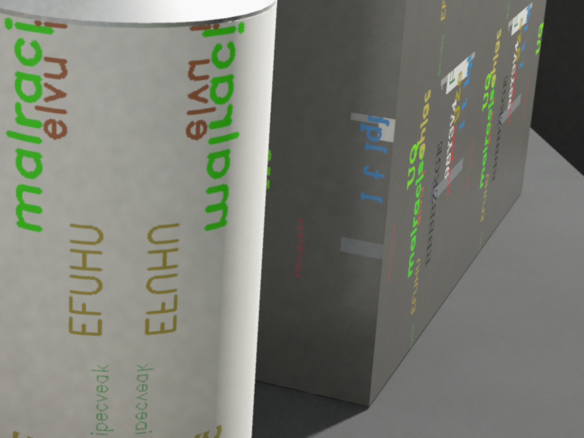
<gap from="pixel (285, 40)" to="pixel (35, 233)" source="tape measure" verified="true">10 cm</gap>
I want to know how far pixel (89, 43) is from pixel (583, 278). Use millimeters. 257 mm
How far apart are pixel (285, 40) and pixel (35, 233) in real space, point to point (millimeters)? 100 mm
